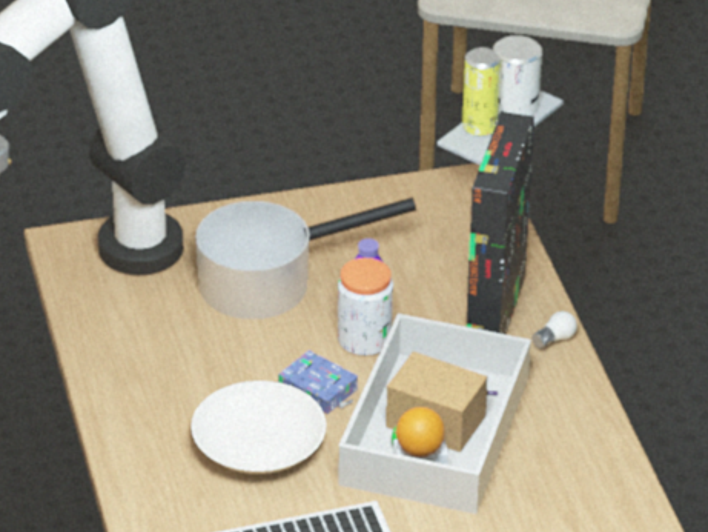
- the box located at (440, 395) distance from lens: 427 cm
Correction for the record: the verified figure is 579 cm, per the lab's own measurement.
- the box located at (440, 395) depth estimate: 579 cm
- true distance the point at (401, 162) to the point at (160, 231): 230 cm
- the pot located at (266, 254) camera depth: 630 cm
